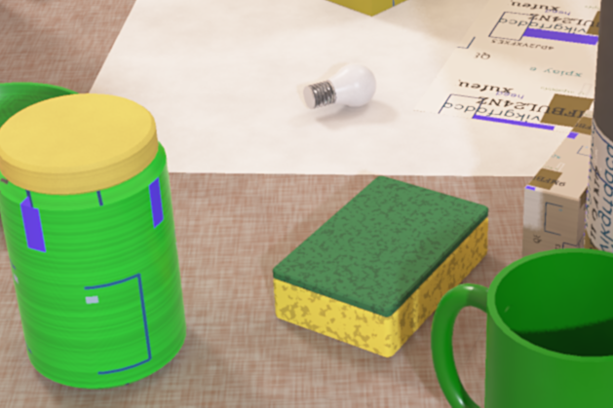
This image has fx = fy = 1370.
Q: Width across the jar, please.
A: 0.08 m.
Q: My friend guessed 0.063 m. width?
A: 0.08 m.
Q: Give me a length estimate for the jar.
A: 0.147 m.
